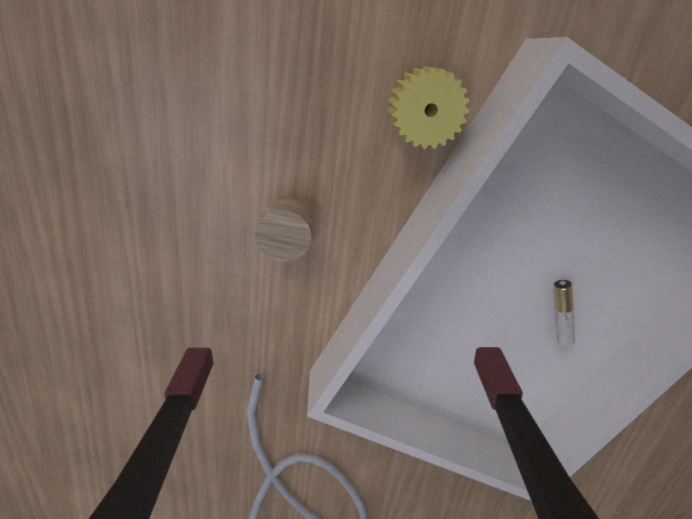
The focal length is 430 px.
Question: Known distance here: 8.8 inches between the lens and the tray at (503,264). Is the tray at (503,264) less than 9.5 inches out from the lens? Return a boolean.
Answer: True

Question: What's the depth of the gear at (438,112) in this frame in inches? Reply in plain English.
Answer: The depth is 6.9 inches.

